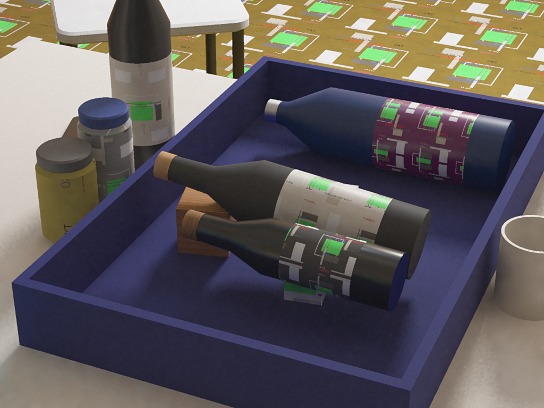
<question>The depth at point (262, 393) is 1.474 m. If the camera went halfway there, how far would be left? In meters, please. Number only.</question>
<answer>0.737</answer>
